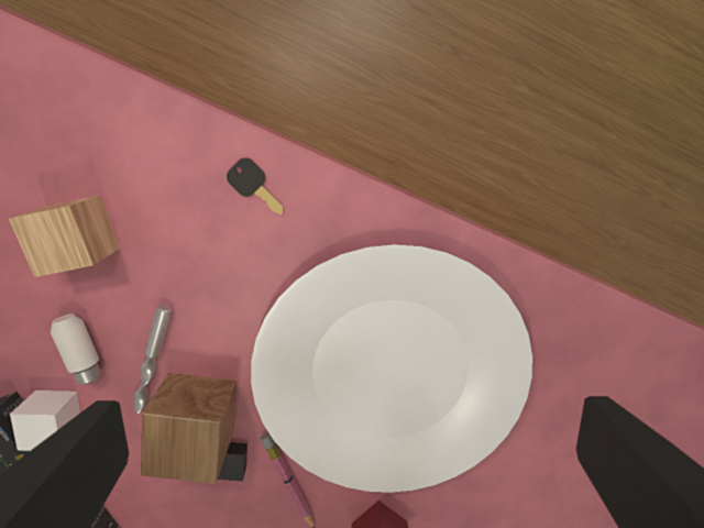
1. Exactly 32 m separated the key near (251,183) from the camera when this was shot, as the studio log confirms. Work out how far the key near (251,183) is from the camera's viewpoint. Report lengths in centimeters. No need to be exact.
Roughly 32cm. The 32 m figure must have the wrong number or unit.
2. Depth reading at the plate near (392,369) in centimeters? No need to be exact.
Approx. 37cm
